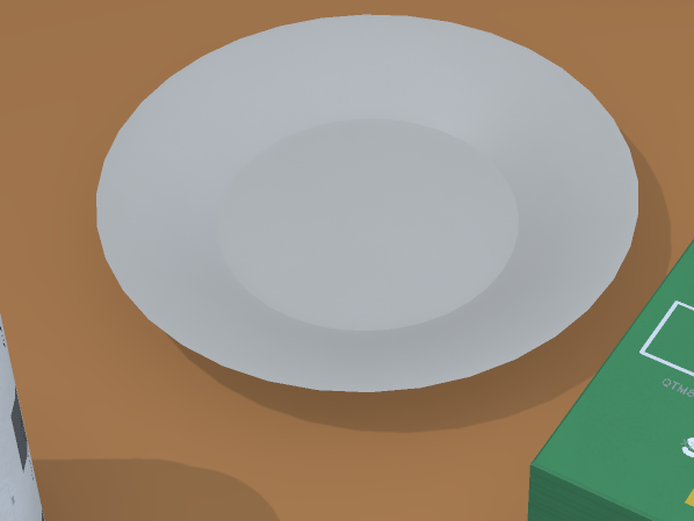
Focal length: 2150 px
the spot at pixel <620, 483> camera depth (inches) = 21.2
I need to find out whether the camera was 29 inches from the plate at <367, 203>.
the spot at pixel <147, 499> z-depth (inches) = 24.7
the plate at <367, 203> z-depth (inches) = 27.7
